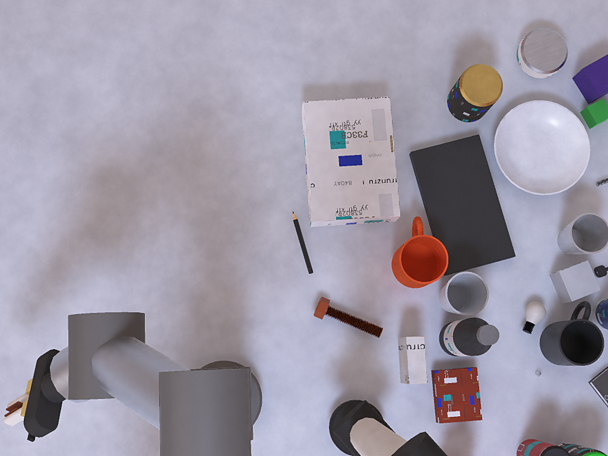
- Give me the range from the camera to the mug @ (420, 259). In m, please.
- 1.6 m
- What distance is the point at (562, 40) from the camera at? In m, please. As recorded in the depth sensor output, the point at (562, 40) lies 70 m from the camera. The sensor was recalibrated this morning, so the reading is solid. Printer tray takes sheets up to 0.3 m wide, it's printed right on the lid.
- It looks closer to 1.6 m, so I'd double-check that 70 m.
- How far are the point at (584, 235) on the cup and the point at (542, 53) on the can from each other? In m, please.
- 0.3 m
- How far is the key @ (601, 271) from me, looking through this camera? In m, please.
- 1.6 m
